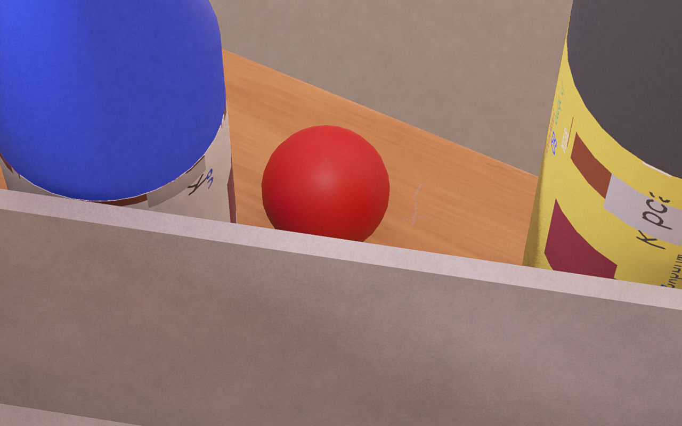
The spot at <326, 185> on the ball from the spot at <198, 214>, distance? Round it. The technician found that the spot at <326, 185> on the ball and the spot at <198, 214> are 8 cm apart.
8 cm
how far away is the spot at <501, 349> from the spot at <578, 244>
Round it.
About 3 cm
